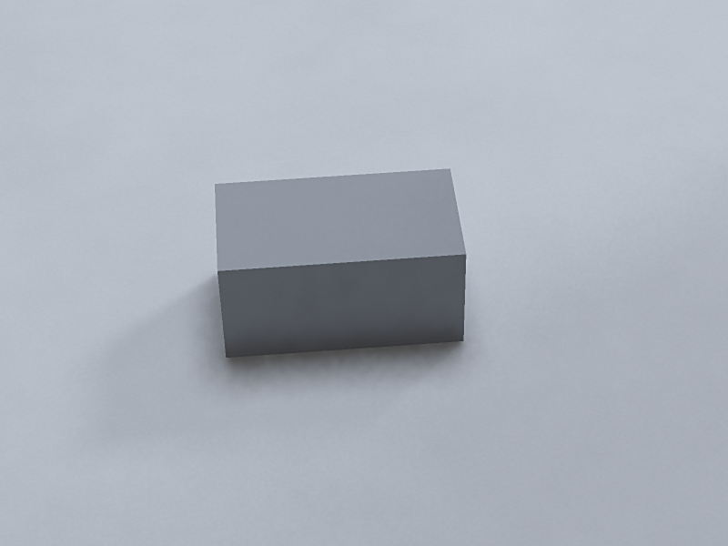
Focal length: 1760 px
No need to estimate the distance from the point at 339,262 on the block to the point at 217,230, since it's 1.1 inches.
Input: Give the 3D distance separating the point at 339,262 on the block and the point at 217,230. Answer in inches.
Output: 1.1 inches
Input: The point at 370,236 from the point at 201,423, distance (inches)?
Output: 2.1 inches
